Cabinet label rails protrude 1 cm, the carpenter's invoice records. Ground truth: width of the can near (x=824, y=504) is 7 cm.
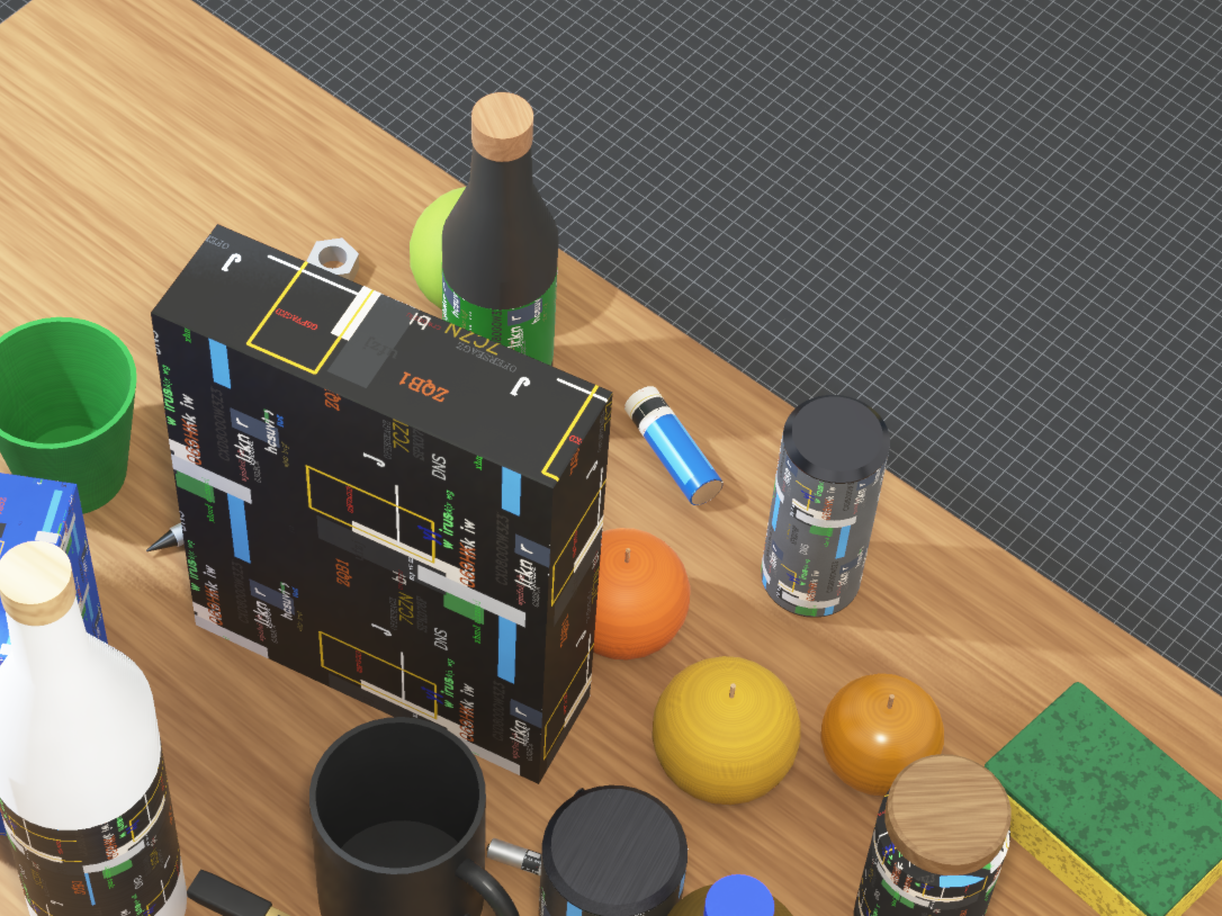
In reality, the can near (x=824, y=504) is 7 cm wide.
